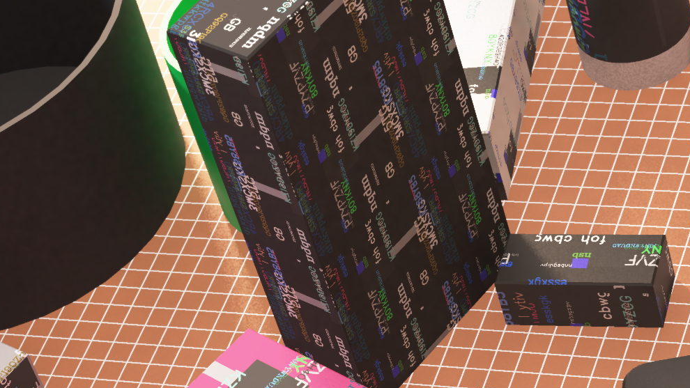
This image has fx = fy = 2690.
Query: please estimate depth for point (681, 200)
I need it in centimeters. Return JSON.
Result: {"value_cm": 104.2}
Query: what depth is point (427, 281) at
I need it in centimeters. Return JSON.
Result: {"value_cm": 99.9}
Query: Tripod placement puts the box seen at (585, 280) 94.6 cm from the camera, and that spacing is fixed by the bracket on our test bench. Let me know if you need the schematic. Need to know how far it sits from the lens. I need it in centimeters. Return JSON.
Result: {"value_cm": 94.6}
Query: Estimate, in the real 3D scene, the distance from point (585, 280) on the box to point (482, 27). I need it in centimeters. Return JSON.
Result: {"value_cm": 13.8}
